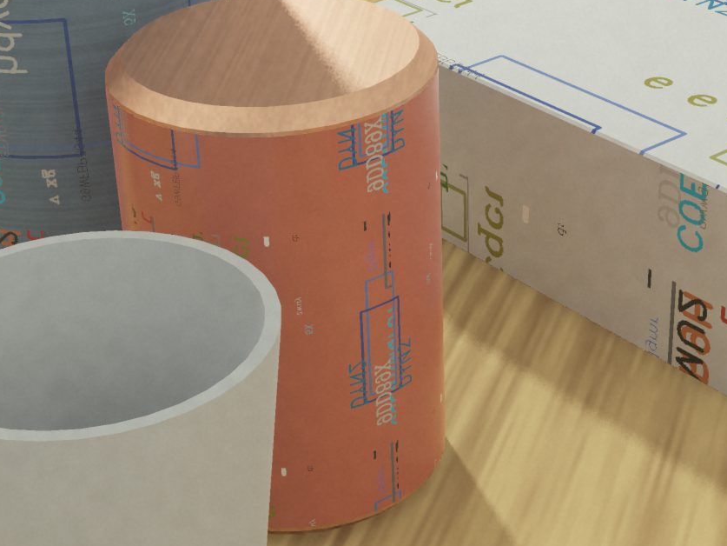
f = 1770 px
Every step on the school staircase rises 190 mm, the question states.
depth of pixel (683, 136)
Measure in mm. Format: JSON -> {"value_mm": 462}
